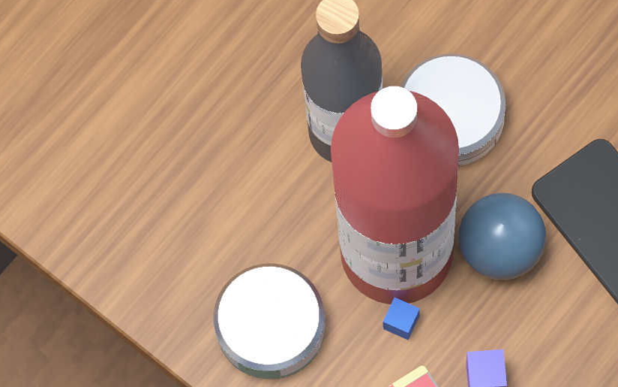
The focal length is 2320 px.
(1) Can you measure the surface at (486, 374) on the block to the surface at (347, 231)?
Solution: roughly 0.16 metres
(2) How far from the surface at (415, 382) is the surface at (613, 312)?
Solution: roughly 0.16 metres
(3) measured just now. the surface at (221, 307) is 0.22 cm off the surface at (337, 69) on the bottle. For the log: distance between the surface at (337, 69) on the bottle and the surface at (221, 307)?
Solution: About 0.22 metres, going by the photo. Is 0.22 cm a typo?
